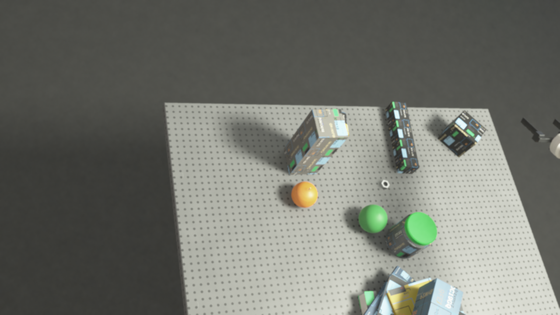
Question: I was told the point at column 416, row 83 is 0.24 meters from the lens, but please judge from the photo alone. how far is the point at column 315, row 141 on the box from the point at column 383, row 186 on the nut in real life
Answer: Approx. 0.29 meters

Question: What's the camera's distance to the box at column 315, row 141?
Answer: Approx. 1.32 meters

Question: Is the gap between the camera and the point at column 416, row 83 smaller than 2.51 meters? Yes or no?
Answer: No

